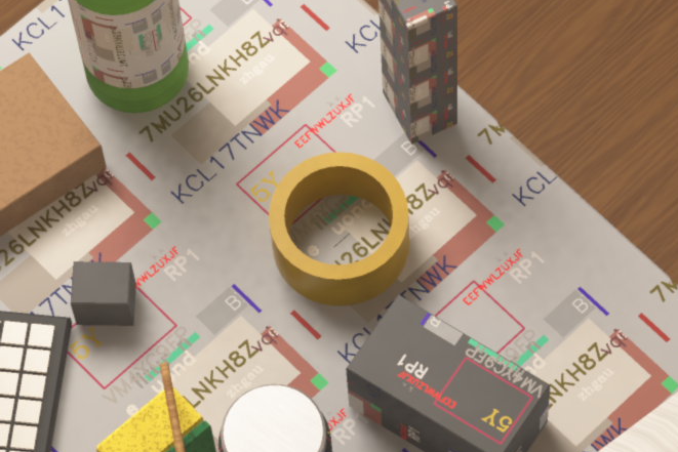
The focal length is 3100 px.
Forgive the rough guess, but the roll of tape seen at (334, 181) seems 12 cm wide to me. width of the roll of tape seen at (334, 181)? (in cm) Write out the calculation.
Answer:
Depth: about 216.5 cm
Edge pixels: (271, 235), (408, 222)
Apparent size = sqrt((408 - 271)^2 + (235 - 222)^2) = 138 px
Physical size = depth * apparent size / focal length = 216.5 * 138 / 3100 = 9.6 cm
